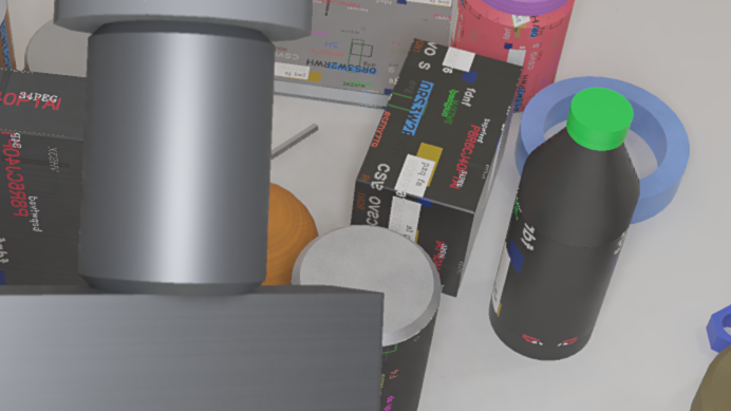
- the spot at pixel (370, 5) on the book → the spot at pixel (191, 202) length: 27.7 inches.
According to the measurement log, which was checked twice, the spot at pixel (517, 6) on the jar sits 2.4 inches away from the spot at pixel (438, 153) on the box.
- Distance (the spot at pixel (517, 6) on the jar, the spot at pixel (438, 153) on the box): 2.4 inches.
